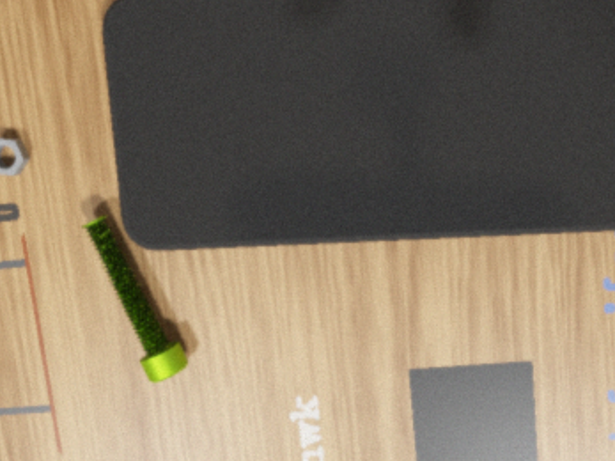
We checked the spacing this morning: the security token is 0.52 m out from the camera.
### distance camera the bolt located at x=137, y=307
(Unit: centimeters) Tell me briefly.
Roughly 24.4 centimeters.

